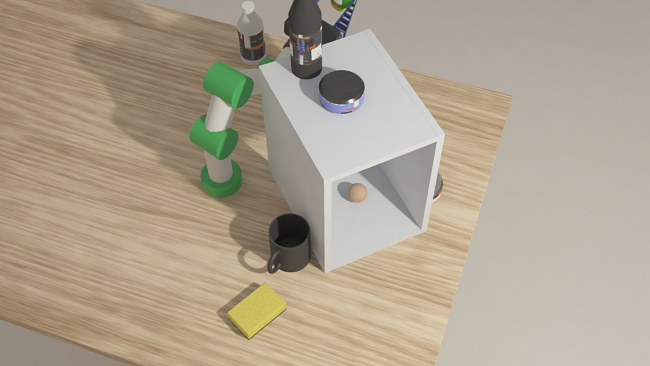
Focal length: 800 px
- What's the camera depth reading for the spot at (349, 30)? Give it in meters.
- Maybe 3.2 m.
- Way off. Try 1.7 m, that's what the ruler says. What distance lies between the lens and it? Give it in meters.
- The stated value is 1.7 m.
